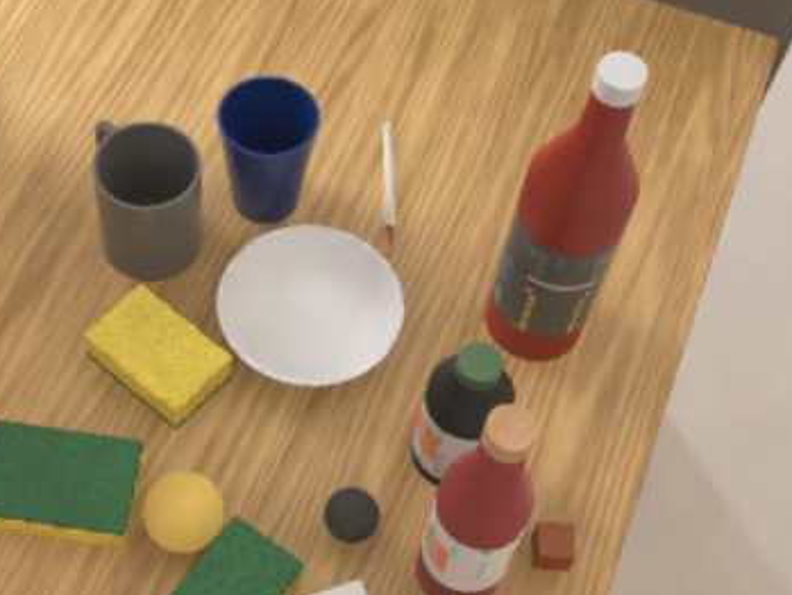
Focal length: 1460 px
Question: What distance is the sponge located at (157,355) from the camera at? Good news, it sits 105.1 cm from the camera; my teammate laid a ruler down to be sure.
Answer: 105.1 cm

